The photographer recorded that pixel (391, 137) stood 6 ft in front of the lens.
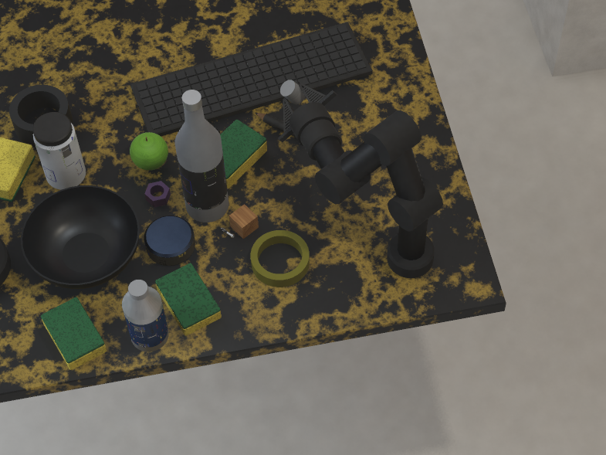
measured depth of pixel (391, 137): 6 ft
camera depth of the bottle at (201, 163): 6.5 ft
